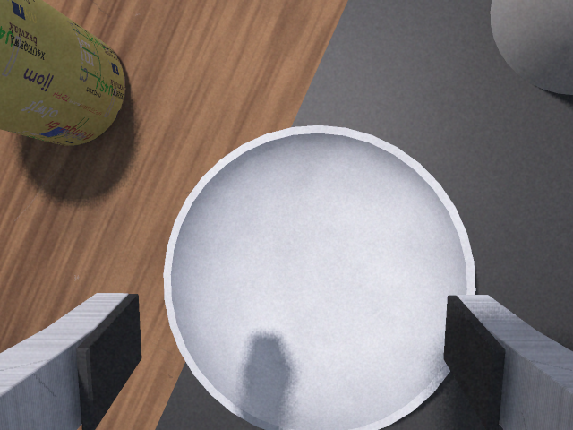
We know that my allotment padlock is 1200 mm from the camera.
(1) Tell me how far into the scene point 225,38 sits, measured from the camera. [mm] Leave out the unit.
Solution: 237
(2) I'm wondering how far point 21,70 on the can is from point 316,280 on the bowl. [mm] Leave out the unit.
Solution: 135
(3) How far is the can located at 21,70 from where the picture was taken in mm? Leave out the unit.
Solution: 176
